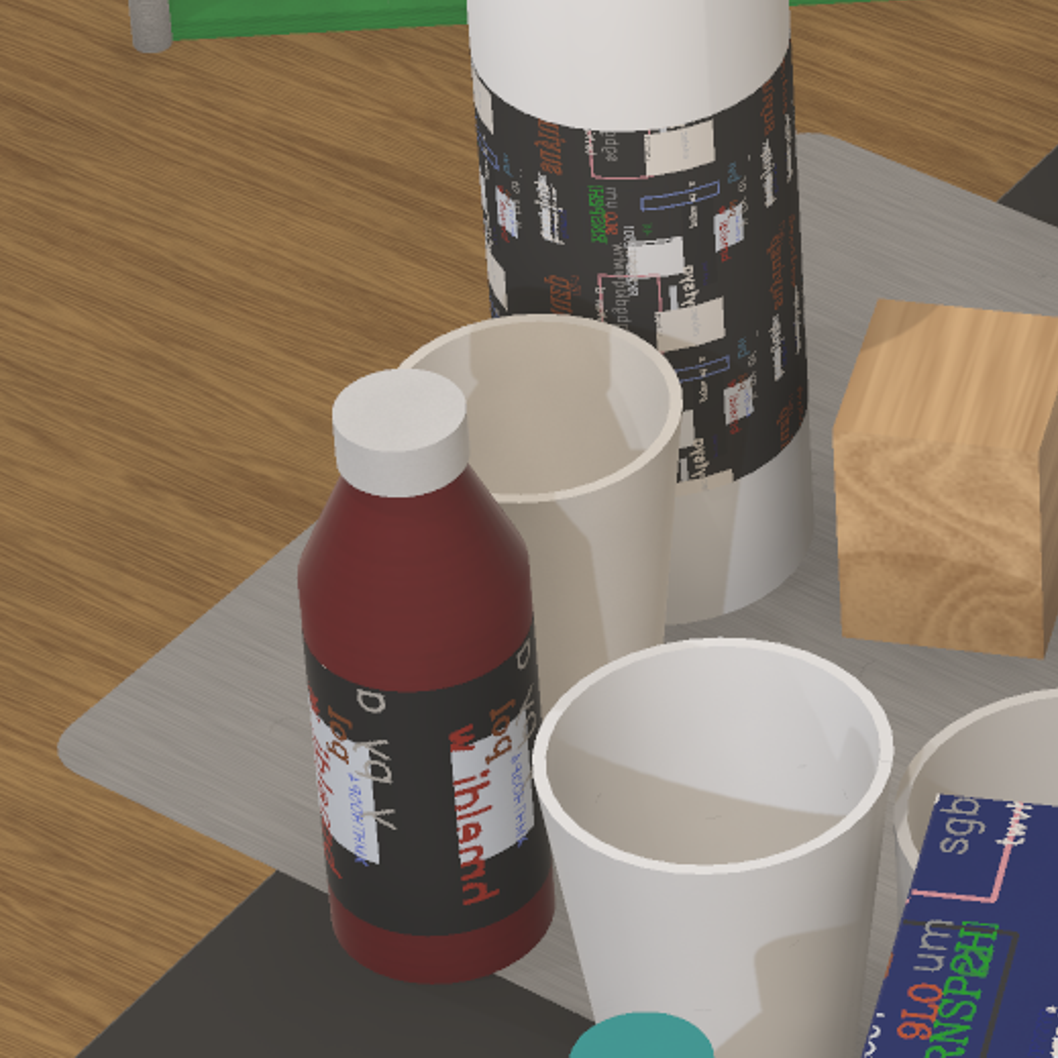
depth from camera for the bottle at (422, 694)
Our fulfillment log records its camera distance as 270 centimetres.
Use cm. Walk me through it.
Depth ≈ 270.0 cm, as given
No estimate is needed, so the answer is 270.0 cm.
